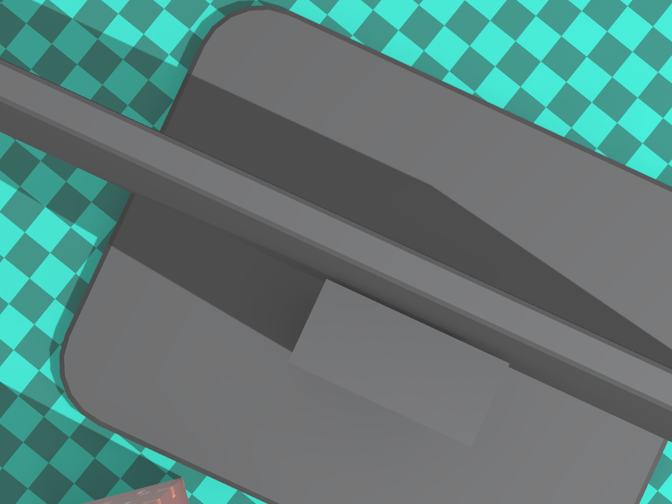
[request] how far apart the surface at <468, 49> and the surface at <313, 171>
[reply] about 75 millimetres
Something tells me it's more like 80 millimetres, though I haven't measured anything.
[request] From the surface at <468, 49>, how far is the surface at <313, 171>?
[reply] about 75 millimetres
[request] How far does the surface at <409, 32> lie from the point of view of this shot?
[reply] about 1029 millimetres
